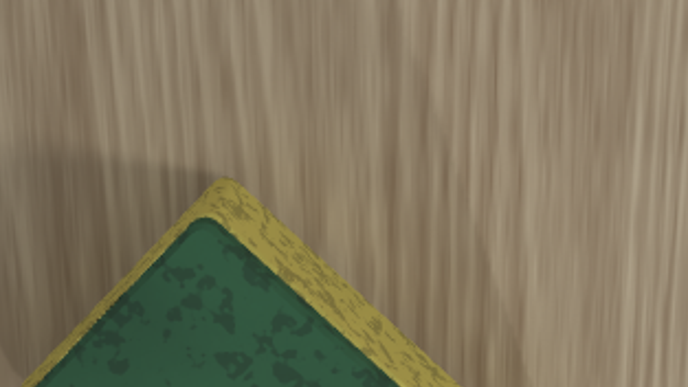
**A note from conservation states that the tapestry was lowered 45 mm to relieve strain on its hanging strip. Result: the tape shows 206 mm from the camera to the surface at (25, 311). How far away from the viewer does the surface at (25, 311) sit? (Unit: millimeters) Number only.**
206

